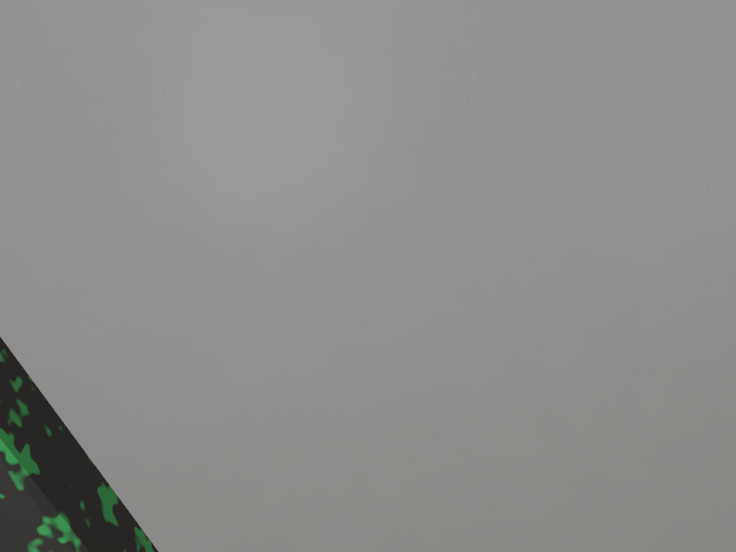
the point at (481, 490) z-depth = 105.8 cm
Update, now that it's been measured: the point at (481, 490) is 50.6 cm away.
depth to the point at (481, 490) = 50.6 cm
